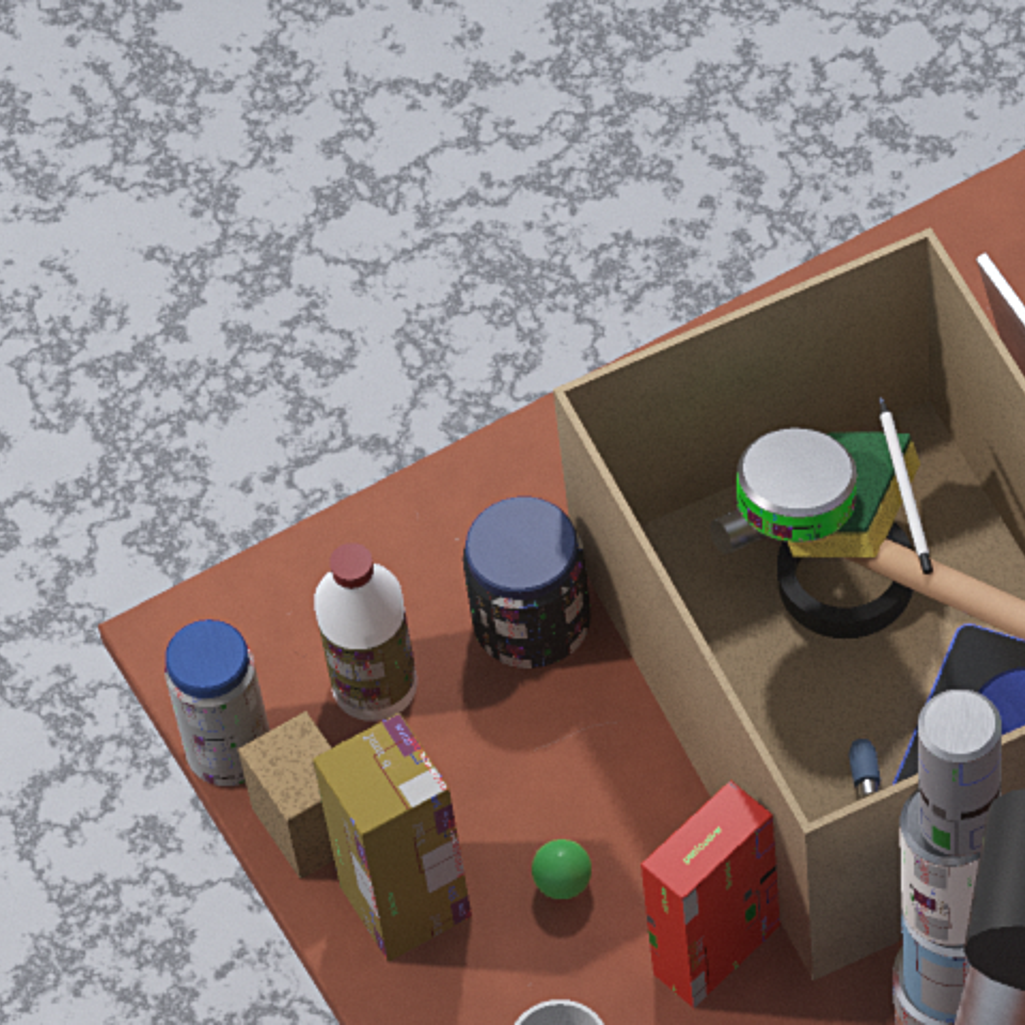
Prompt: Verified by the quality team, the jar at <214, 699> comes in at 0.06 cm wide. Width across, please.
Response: I think there's been a mix-up: it looks like 0.06m, not 0.06 cm.

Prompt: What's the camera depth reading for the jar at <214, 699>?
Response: It's 3.68m away.

